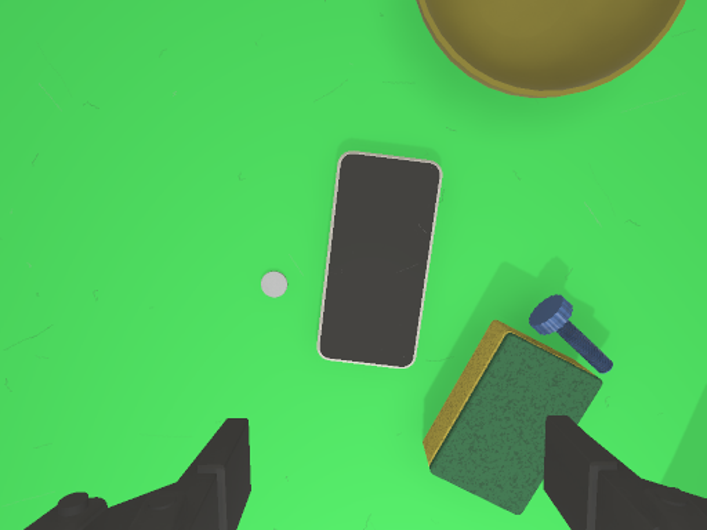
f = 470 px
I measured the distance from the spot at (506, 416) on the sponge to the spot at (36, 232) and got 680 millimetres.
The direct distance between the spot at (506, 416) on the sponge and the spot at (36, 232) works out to 680 millimetres.
